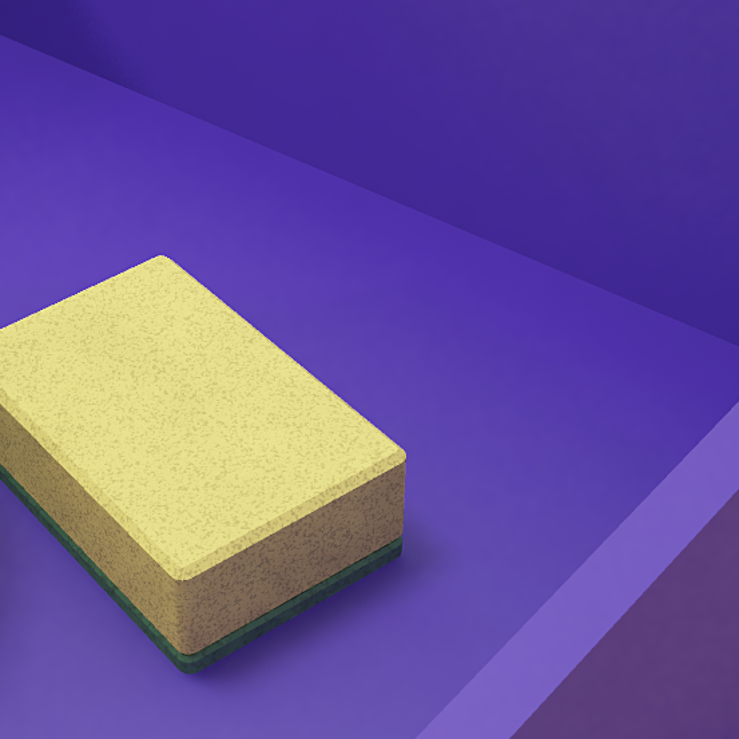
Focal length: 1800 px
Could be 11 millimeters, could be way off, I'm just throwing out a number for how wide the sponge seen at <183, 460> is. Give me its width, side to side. 72 millimeters
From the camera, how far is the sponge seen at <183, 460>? 414 millimeters
